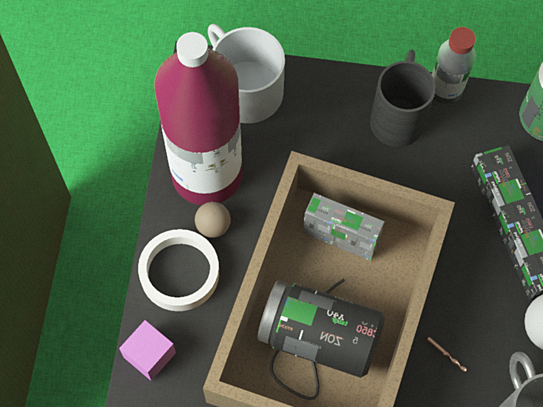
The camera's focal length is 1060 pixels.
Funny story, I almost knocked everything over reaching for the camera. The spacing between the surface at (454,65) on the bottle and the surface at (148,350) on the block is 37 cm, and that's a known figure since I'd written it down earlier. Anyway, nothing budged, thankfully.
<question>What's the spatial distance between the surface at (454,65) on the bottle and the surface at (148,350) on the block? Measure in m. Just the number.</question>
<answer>0.37</answer>
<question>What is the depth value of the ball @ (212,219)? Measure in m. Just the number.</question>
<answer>0.941</answer>
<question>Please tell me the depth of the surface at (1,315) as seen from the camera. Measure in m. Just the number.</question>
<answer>1.23</answer>
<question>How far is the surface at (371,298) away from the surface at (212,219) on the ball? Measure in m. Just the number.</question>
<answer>0.157</answer>
